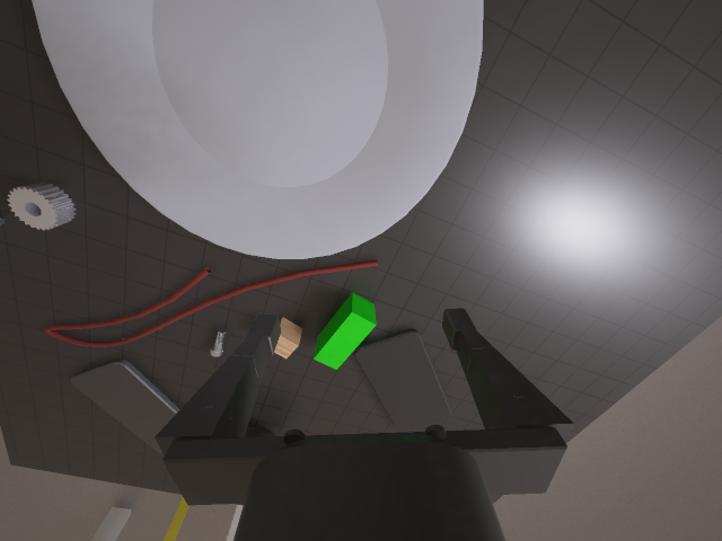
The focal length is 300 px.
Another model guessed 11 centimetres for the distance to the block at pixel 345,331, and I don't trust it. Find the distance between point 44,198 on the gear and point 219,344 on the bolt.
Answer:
About 18.2 centimetres.
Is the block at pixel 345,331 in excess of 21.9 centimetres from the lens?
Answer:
Yes.
